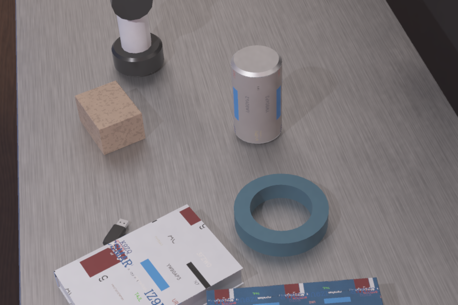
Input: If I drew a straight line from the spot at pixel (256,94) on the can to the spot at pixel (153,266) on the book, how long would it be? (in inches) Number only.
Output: 10.4
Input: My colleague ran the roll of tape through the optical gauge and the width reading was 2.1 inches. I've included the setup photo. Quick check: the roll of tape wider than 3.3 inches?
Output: No
